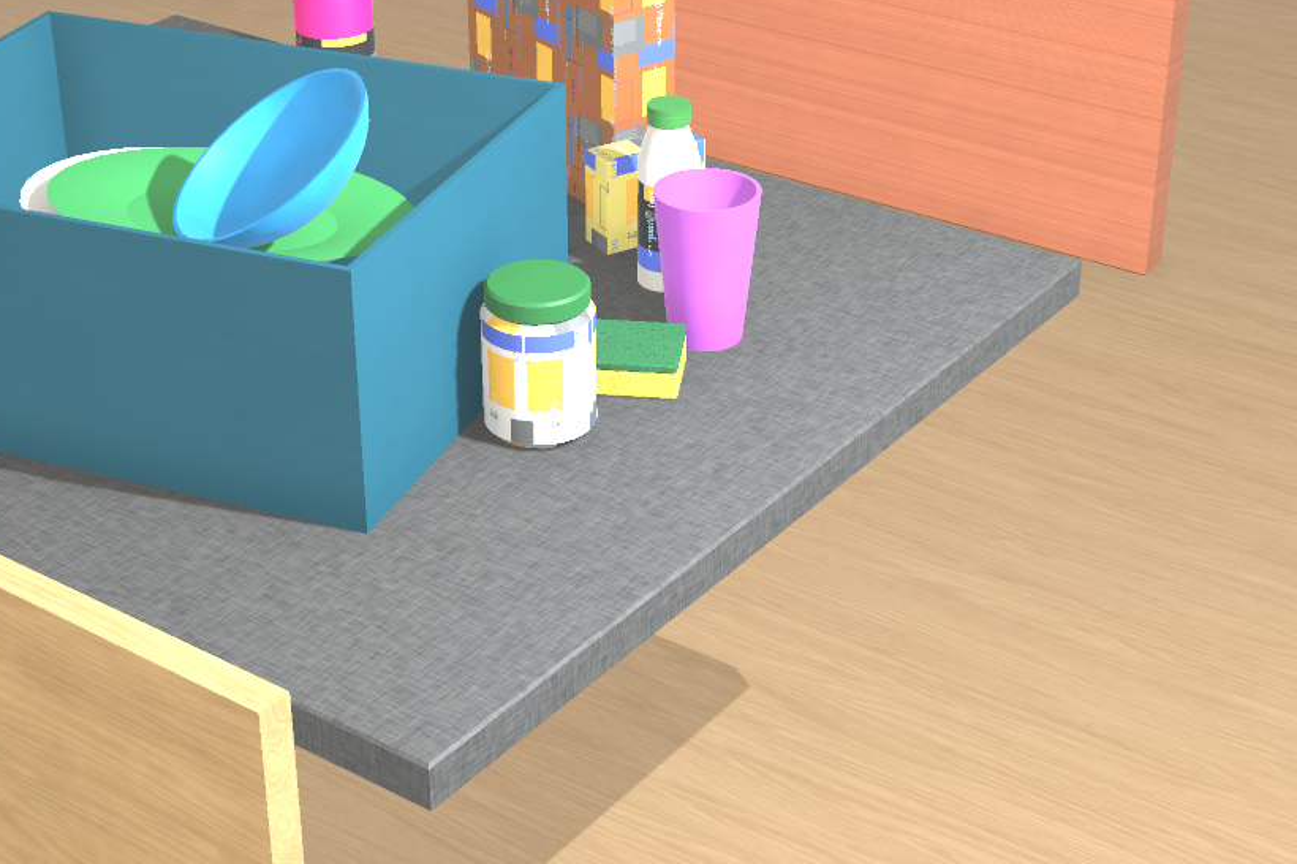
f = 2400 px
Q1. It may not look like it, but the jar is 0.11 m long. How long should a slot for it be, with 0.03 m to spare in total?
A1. 0.14 m

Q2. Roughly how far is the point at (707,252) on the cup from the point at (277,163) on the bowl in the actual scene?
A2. 0.27 m

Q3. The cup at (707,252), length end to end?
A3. 0.12 m

